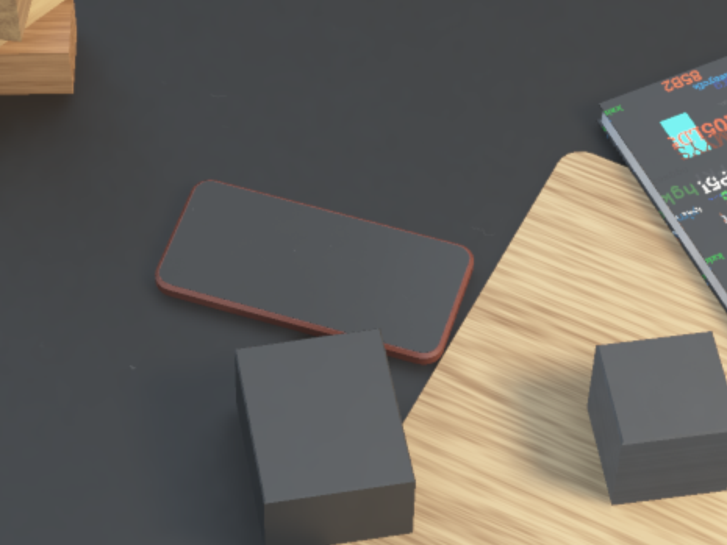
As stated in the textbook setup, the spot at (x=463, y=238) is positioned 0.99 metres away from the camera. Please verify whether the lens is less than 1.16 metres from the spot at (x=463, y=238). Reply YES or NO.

YES

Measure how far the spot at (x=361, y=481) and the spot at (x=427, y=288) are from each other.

Straight line: 0.1 metres.

